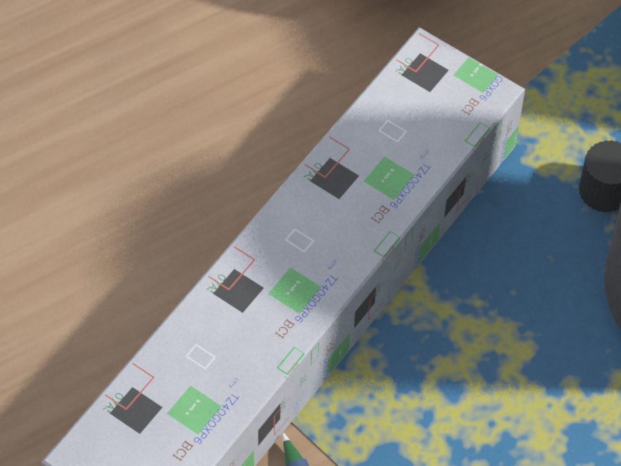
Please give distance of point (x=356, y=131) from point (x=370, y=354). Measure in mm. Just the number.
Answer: 73
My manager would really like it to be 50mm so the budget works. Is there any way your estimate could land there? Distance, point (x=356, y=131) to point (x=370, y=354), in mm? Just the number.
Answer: 73
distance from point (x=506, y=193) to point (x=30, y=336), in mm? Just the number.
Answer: 168
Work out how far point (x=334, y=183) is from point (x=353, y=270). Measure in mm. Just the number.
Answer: 33
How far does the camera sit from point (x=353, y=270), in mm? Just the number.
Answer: 709
